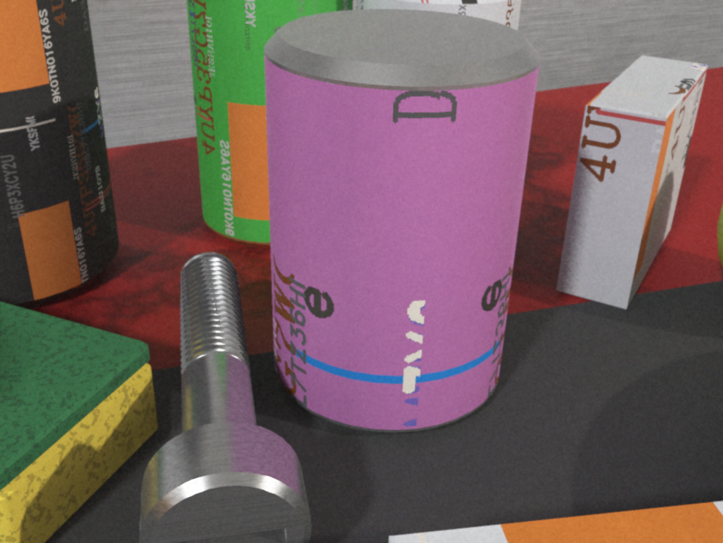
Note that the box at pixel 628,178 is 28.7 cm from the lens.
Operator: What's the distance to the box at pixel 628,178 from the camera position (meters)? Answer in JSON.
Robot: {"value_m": 0.287}
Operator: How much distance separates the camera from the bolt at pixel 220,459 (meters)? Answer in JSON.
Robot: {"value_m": 0.175}
